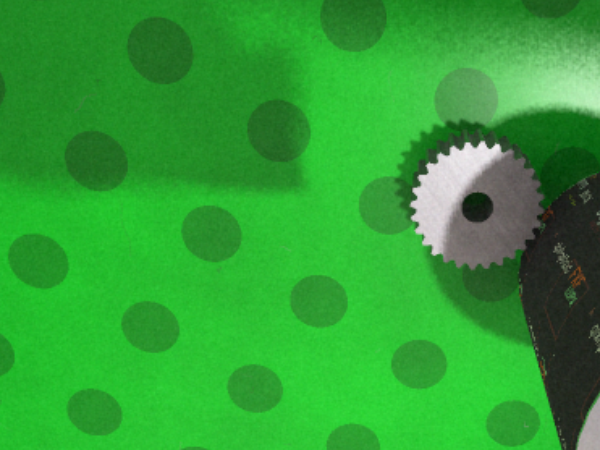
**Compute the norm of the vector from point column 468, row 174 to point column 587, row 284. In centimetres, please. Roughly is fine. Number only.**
6

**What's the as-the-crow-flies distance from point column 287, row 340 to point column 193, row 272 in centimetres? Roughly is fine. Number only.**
4

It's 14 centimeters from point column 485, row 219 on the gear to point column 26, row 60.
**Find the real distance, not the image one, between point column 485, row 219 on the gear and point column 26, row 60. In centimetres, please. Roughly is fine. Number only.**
14

